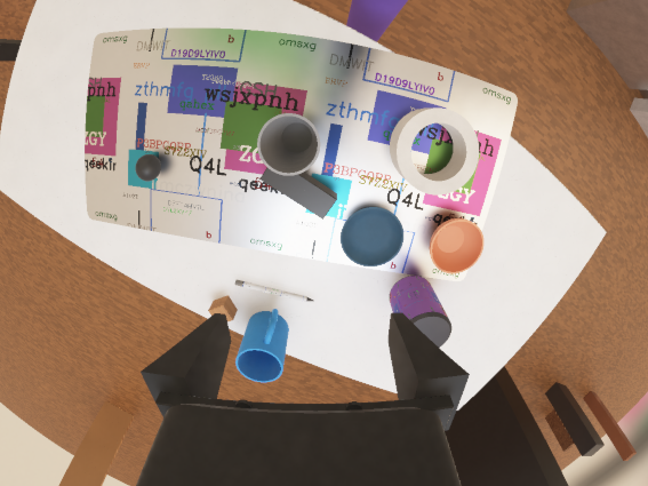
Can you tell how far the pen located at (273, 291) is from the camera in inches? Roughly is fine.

20

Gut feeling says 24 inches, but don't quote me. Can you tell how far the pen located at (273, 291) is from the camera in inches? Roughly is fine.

20

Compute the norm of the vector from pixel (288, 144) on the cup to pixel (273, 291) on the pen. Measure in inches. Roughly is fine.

9

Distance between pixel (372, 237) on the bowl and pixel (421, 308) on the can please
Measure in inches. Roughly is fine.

5

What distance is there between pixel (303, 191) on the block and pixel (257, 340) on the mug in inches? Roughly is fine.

9

